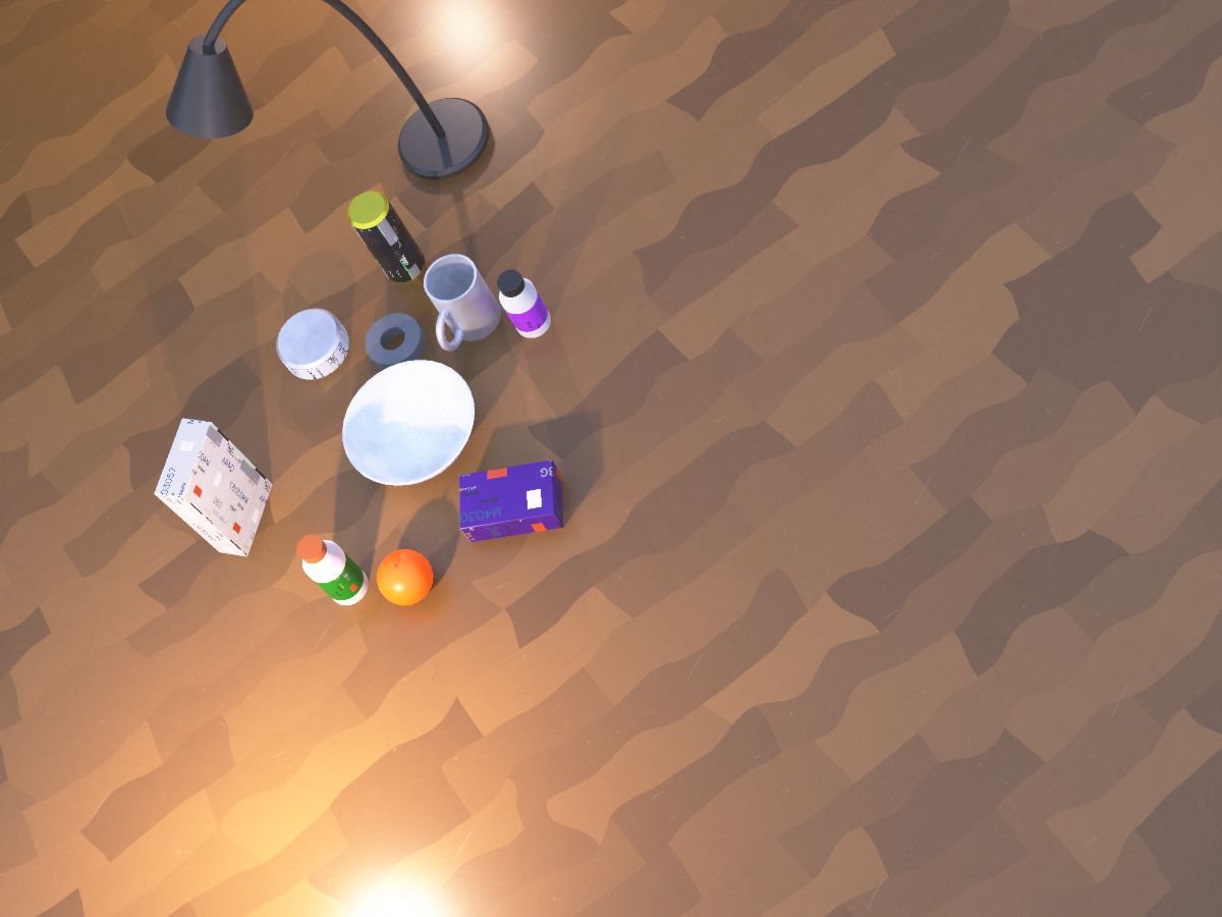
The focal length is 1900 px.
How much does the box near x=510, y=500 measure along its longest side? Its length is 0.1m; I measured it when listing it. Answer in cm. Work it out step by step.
True size: about 10.0 cm (your figure)
No estimate is needed, so the answer is 10.0 cm.
